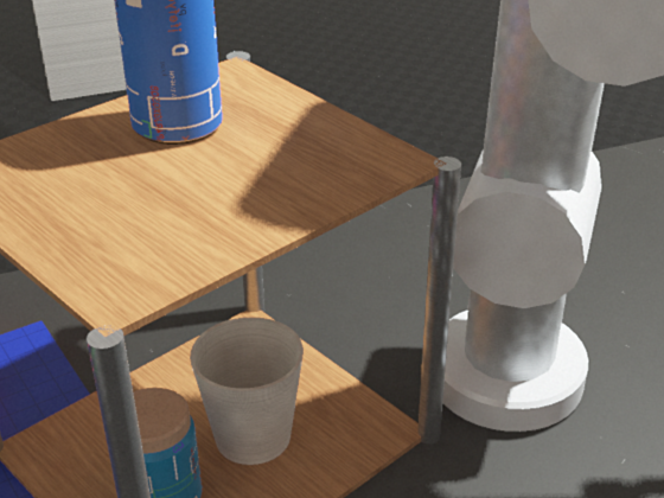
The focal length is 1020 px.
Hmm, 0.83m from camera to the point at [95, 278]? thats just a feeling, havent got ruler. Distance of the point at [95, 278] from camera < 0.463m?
no
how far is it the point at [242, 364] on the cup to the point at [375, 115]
2.278m
